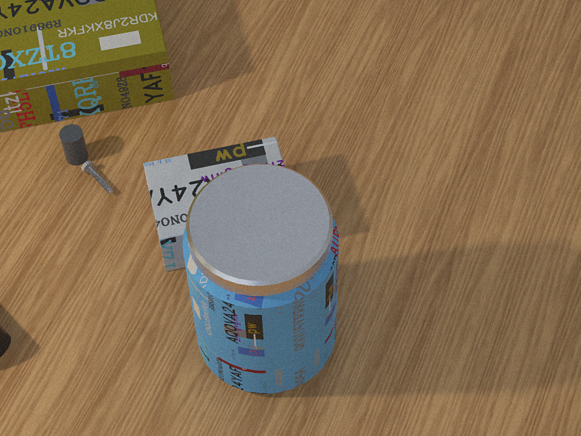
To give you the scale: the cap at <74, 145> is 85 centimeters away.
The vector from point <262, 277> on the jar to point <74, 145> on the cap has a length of 24.7 centimeters.
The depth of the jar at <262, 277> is 66.1 centimeters.
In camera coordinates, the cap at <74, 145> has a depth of 85 centimeters.
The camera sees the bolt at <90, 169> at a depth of 85.9 centimeters.
